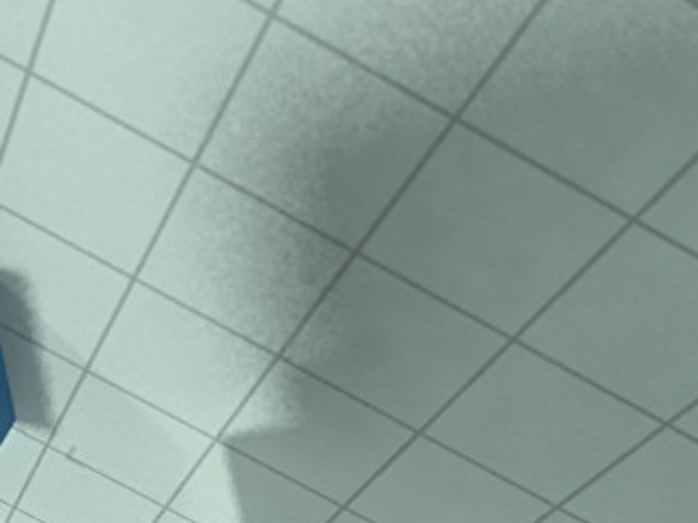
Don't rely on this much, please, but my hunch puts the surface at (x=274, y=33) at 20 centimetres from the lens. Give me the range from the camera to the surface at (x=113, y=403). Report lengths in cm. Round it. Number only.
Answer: 12
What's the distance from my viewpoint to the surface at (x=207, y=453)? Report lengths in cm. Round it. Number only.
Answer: 12
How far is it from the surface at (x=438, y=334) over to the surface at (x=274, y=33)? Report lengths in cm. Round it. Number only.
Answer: 4
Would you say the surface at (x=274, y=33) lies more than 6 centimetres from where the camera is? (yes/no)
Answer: Yes
